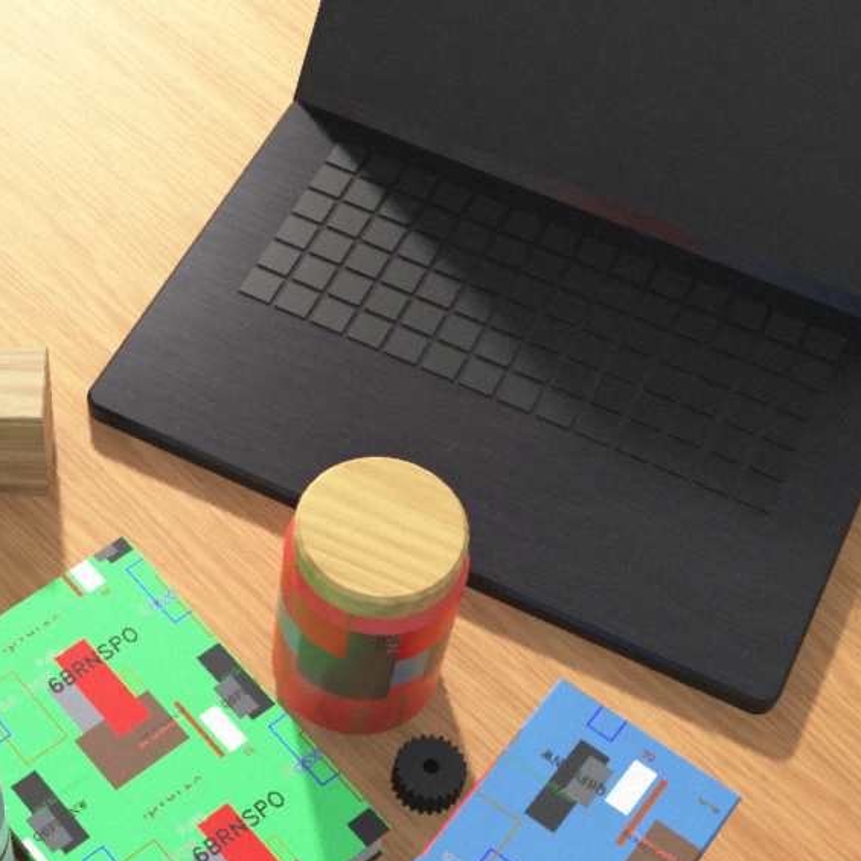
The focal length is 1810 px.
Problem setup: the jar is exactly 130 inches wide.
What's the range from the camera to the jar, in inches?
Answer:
26 inches
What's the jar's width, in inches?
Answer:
I think there's been a mix-up: it looks like 2.7 inches, not 130 inches.
